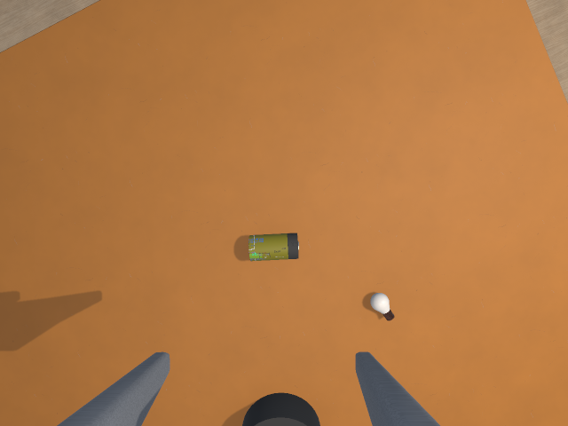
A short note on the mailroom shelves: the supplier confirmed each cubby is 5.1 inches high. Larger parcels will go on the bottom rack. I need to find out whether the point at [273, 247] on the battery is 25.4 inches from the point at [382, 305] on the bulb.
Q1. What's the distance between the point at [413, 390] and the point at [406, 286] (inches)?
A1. Approx. 5.8 inches

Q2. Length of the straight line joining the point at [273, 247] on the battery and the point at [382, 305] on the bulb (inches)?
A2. Approx. 6.2 inches

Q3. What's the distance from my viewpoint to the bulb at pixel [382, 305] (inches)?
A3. Approx. 16.3 inches

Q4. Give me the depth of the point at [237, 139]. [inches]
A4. Approx. 16.5 inches

